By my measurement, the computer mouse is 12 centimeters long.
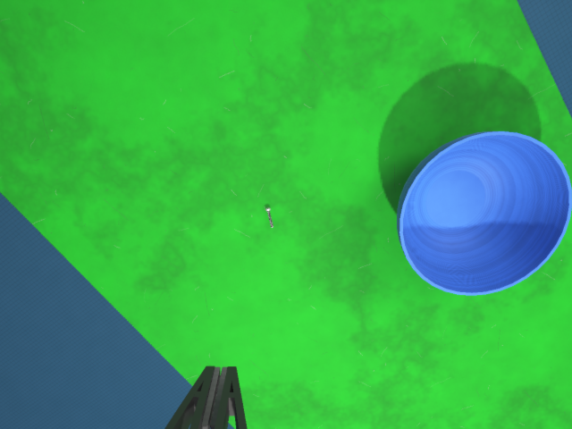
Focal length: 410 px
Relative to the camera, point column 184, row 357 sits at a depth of 50 centimeters.
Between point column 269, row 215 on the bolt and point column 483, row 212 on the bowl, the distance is 24 centimeters.
